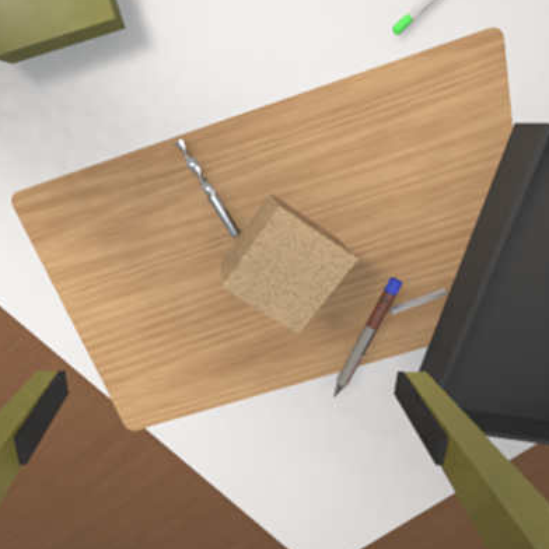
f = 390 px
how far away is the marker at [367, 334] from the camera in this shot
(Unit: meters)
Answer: 0.387 m
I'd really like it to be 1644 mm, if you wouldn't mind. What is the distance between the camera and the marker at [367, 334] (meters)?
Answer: 0.387 m
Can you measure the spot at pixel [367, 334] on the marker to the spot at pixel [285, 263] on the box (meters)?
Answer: 0.134 m
